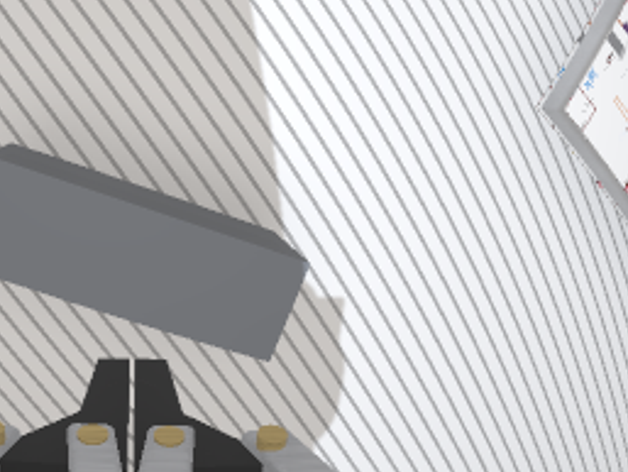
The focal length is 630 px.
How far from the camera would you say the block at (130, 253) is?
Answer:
18.9cm
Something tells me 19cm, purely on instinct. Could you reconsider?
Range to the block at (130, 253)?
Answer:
18.9cm
